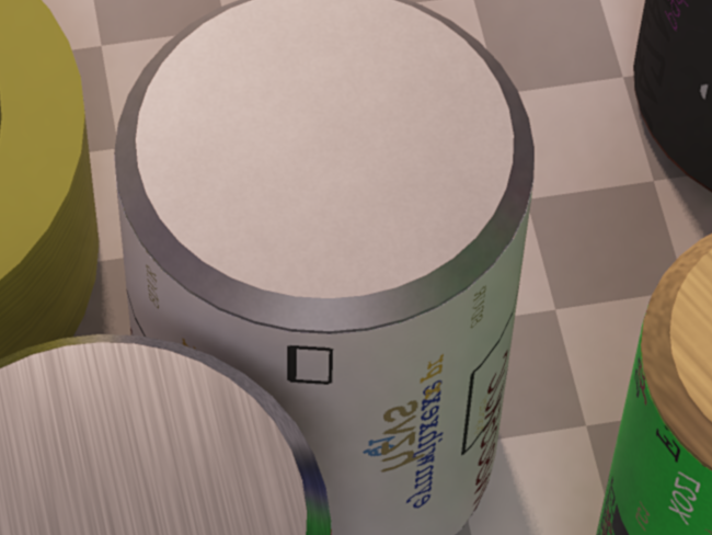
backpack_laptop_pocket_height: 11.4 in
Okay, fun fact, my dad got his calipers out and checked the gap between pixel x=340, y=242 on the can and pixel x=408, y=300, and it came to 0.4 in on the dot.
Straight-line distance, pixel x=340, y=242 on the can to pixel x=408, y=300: 0.4 in.
